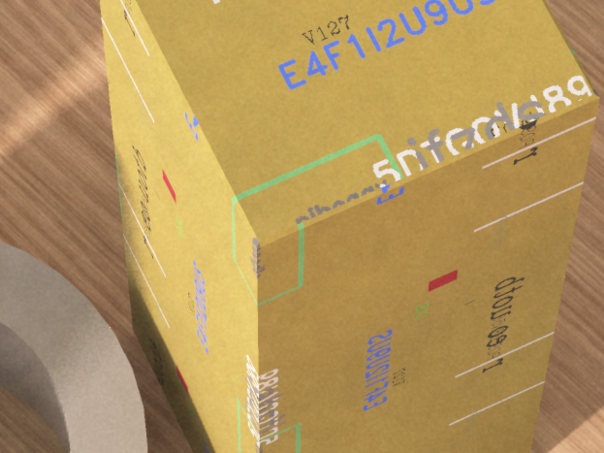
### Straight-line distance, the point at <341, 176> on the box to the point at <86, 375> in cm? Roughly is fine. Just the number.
17

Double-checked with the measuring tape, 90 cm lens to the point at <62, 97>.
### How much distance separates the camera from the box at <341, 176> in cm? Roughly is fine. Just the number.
66

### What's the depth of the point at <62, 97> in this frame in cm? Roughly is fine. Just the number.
90

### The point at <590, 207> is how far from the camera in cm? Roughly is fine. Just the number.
89

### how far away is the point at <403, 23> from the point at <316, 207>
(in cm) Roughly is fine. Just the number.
4

